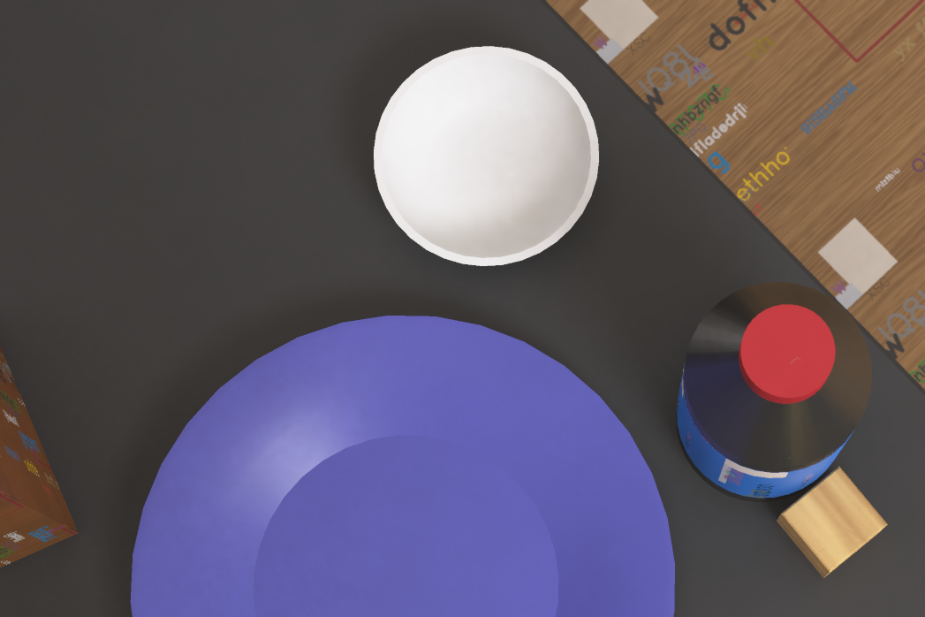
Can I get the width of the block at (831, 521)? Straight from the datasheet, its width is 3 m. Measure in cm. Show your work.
3 m can't be right, so I'll go by the picture.
Distance ~ 98.0 cm
Endpoints: (799, 547), (863, 495)
Size in pixels = sqrt((863 - 799)**2 + (547 - 495)**2) = 82 px
Focal length ~ 2730 px
Physical size = distance * size in pixels / focal length = 98.0 * 82 / 2730 = 2.9 cm
